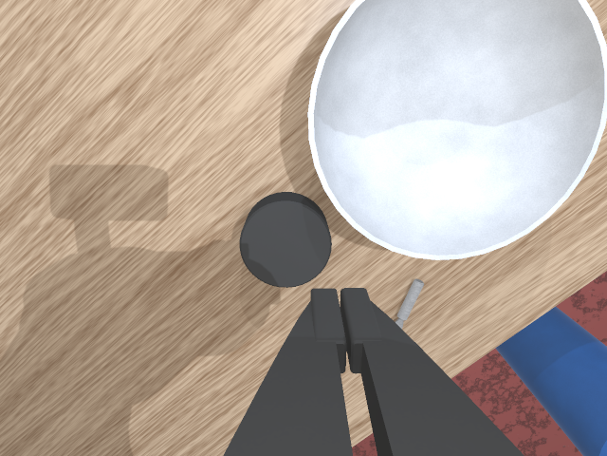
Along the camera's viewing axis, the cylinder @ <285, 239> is 253 mm out.
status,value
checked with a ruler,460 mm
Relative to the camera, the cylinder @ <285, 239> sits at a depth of 460 mm.
